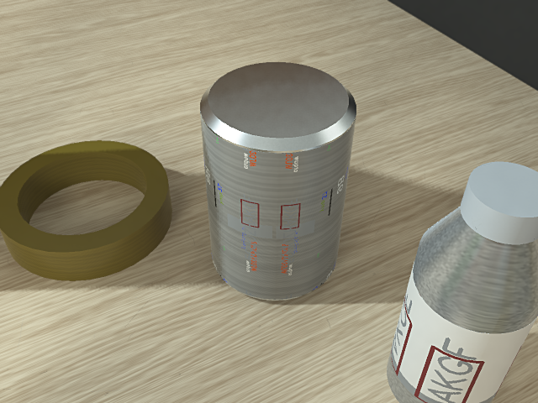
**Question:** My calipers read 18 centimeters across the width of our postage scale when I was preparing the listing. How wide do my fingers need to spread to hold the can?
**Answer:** 6.9 centimeters

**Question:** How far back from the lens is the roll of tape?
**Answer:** 31.8 centimeters

